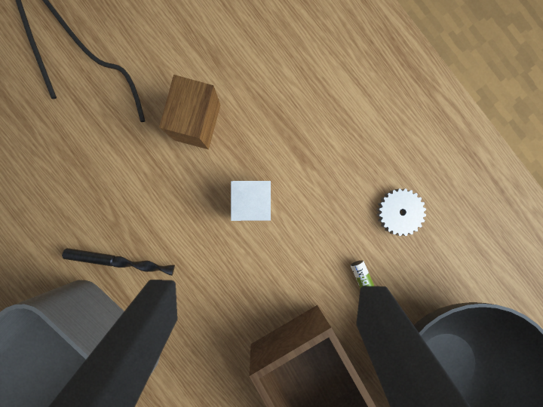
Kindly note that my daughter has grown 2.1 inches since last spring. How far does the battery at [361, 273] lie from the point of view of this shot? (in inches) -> The battery at [361, 273] is at a depth of 12.2 inches.
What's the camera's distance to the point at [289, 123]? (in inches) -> The distance between the lens and the point at [289, 123] is 12.7 inches.
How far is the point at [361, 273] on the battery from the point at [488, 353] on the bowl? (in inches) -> Straight-line distance, the point at [361, 273] on the battery to the point at [488, 353] on the bowl: 6.3 inches.
